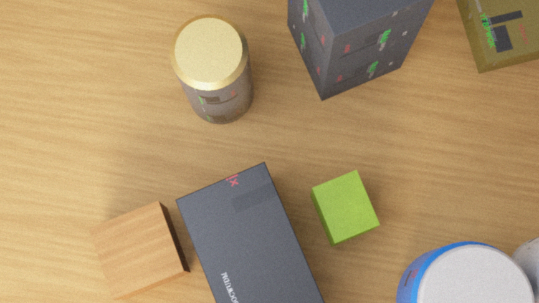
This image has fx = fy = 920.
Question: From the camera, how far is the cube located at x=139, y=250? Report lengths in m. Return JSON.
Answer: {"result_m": 0.66}

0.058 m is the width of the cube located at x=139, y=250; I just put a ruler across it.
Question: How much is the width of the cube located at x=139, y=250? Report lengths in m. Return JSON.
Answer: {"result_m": 0.058}

